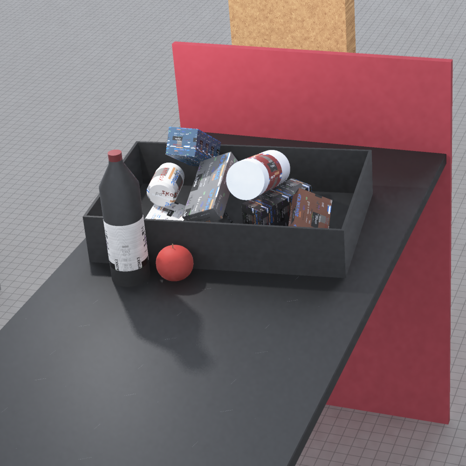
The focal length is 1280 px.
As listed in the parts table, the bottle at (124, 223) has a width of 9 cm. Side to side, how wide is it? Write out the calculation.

True span ≈ 9.0 cm (as stated)
So the width is 9.0 cm.
